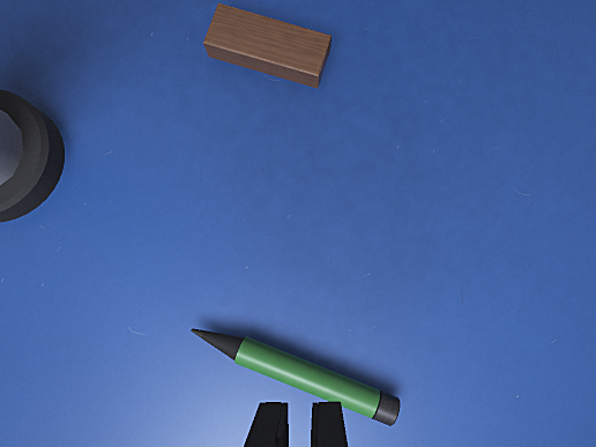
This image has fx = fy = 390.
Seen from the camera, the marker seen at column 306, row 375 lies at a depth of 23.7 cm.
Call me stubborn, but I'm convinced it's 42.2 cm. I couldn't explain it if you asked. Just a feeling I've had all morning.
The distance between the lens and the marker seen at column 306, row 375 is 23.7 cm.
